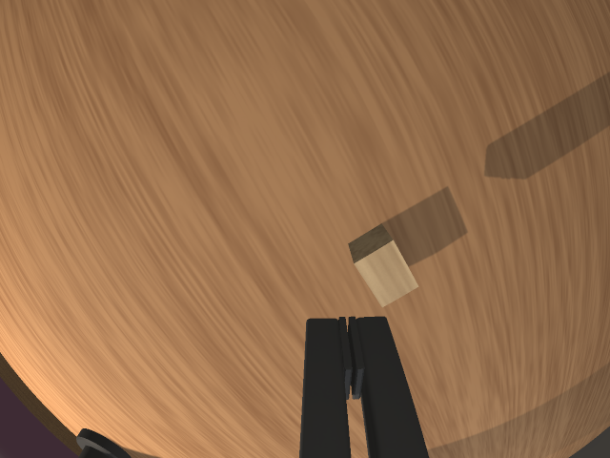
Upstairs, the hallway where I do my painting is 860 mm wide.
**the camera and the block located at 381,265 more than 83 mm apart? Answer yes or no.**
yes

